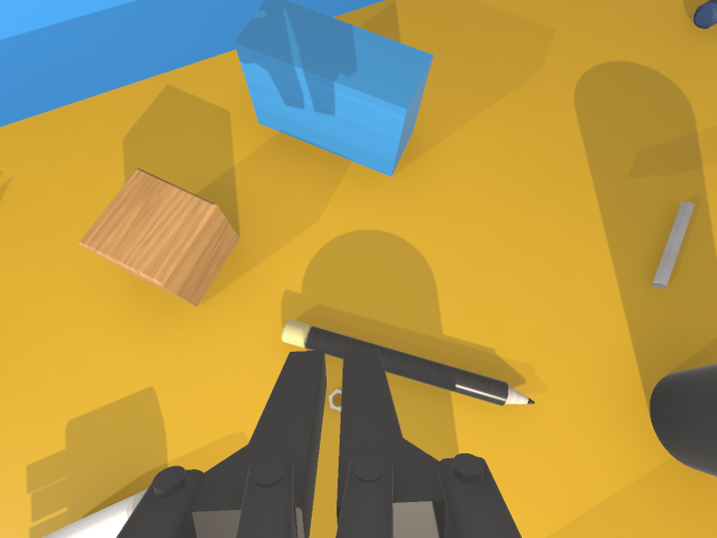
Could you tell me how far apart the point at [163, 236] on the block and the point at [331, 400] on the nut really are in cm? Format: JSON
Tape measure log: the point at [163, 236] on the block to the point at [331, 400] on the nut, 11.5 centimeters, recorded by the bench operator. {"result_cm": 11.5}
